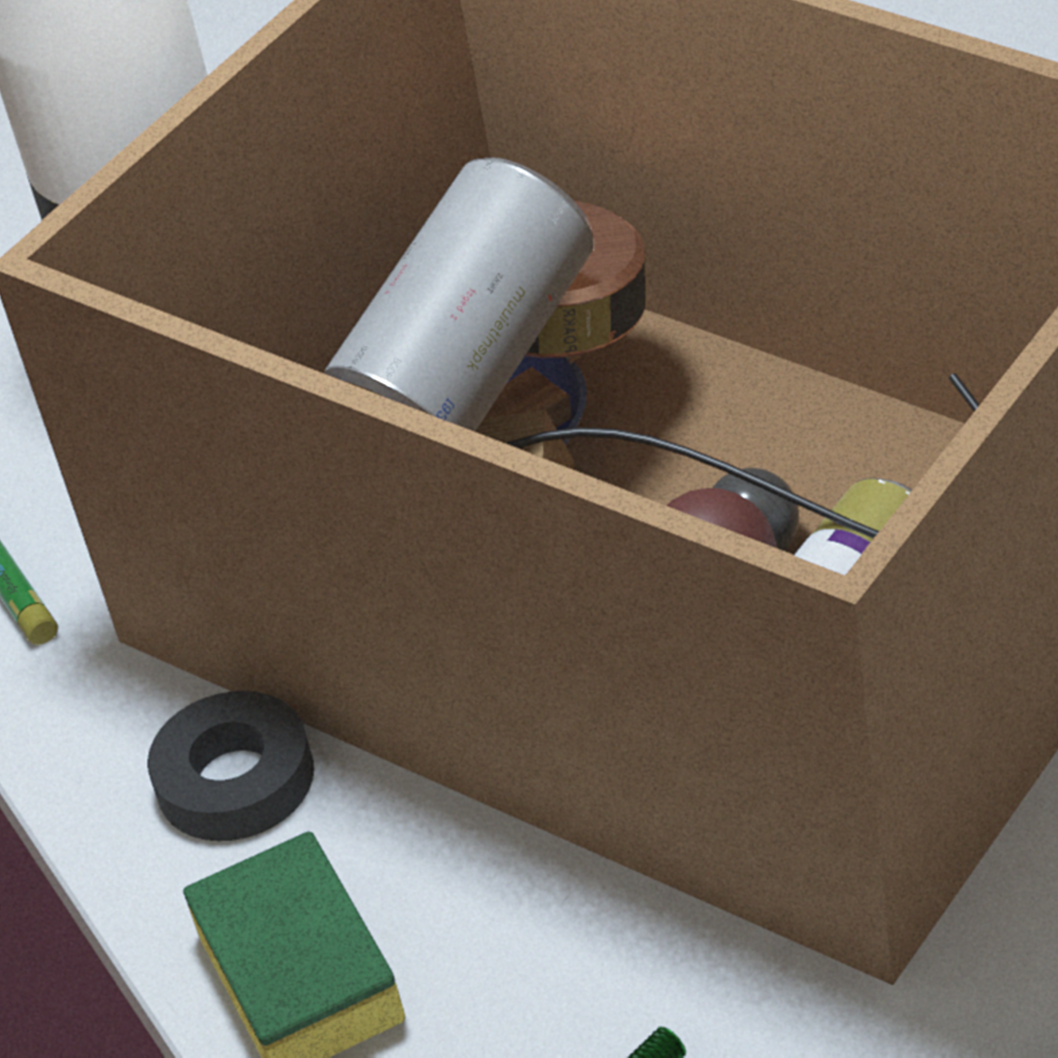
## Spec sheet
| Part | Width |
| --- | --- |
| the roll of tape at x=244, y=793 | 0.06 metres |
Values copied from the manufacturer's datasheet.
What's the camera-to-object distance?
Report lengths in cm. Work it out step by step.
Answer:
Real size ≈ 6.0 cm (from the question)
Edge pixels: (154, 791), (307, 740)
Size in pixels = √((307 - 154)² + (791 - 740)²) = 161 px
Focal length ≈ 3140 px
Depth = focal length · real size / size in pixels = 3140 · 6.0 / 161 = 117.0 cm
